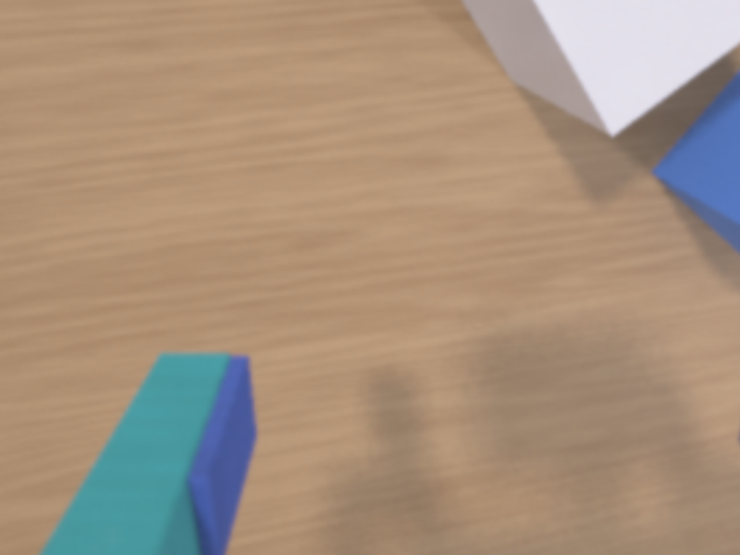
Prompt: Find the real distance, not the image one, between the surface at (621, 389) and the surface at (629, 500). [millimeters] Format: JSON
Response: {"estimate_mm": 43}

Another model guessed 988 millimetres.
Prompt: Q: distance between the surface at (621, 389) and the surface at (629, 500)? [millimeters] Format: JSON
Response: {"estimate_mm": 43}

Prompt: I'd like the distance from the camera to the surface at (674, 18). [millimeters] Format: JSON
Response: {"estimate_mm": 129}

